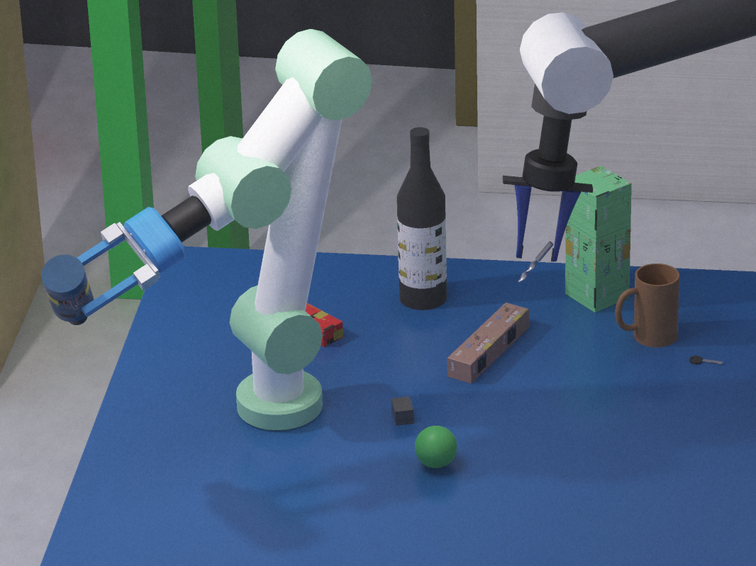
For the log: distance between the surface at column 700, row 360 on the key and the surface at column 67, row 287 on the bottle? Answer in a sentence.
Between the surface at column 700, row 360 on the key and the surface at column 67, row 287 on the bottle, the distance is 1.03 meters.
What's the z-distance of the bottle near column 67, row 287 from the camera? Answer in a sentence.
Seen from the camera, the bottle near column 67, row 287 lies at a depth of 4.2 meters.
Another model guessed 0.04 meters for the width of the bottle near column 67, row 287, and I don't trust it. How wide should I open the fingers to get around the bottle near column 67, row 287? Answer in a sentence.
Width-wise, the bottle near column 67, row 287 comes in at 0.06 meters.
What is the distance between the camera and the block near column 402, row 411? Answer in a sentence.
The camera is separated from the block near column 402, row 411 by 4.52 meters.
